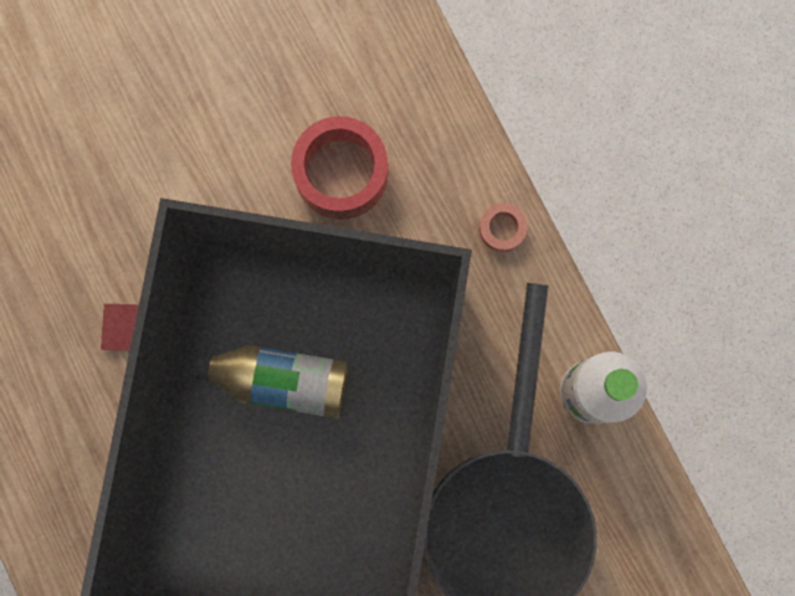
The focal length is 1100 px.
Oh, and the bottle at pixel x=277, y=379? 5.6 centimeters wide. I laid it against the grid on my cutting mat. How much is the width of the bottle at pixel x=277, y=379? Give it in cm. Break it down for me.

True size = 5.6 cm (given)
There's nothing to calculate: the width is 5.6 cm.
